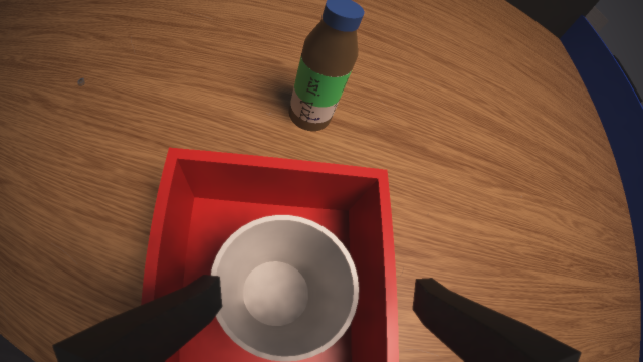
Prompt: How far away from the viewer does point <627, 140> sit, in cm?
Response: 46.7 cm from the camera.

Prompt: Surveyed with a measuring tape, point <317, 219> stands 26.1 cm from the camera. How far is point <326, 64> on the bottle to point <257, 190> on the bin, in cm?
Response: It comes to 11.4 cm.

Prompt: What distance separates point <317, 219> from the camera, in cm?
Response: The camera is 26.1 cm from point <317, 219>.

